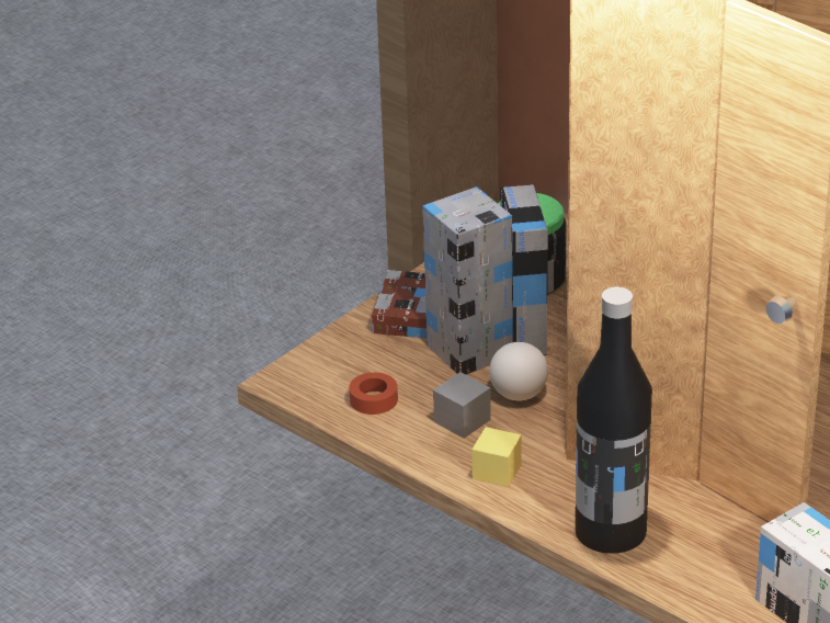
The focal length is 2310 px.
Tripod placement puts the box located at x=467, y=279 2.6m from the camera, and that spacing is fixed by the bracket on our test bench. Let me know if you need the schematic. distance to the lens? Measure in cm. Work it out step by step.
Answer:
Depth ~ 260.0 cm (as stated)
So the depth is 260.0 cm.
